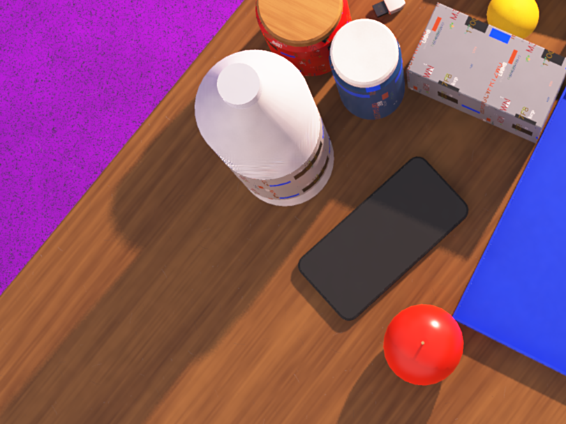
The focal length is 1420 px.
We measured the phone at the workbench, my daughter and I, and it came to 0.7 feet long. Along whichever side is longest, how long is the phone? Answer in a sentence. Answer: It's 0.7 feet long.
